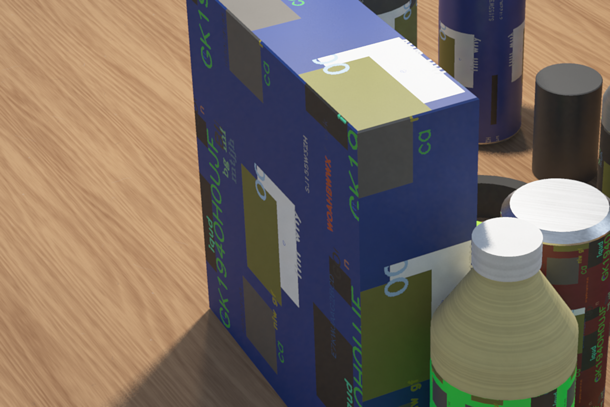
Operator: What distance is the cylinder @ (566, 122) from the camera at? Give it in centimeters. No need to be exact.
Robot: 106
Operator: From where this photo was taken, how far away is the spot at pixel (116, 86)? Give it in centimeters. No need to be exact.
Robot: 121
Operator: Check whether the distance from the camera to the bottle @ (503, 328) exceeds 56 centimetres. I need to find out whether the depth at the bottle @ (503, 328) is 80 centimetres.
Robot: yes
